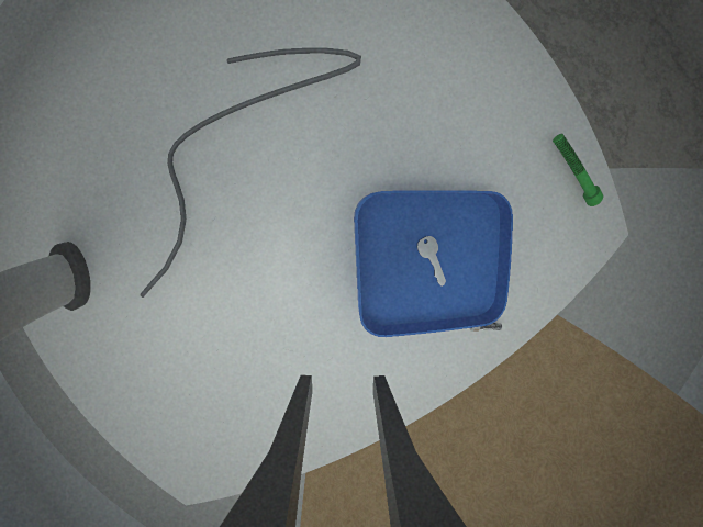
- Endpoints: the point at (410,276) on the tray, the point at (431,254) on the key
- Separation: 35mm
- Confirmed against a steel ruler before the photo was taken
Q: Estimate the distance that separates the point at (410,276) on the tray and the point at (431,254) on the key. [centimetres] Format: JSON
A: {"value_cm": 3.5}
